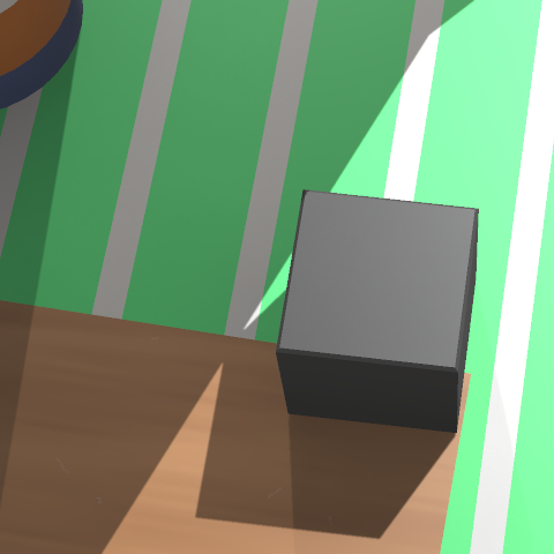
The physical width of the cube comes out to 4.2 centimeters.
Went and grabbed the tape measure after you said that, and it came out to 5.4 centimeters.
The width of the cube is 5.4 centimeters.
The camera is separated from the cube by 56.6 centimeters.
